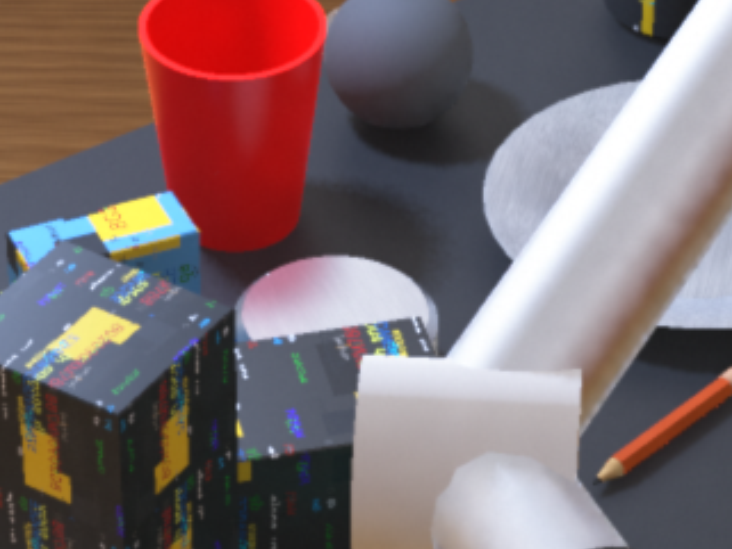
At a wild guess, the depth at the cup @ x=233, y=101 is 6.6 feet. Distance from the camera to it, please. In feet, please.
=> The cup @ x=233, y=101 sits about 5.9 feet away.
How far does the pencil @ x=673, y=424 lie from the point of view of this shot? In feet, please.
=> 5.7 feet from the camera.
